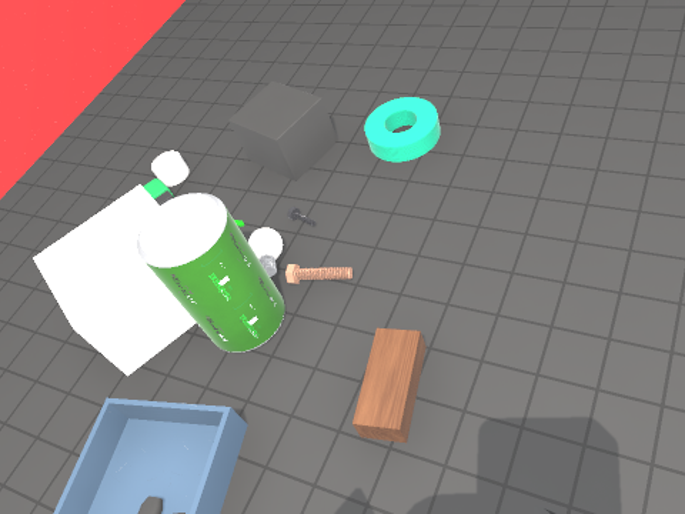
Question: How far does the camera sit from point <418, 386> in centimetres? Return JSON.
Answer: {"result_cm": 44.8}

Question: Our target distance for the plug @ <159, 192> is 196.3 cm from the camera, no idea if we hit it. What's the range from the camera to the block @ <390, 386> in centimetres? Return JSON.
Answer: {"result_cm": 42.8}

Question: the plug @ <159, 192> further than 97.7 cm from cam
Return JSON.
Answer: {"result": false}

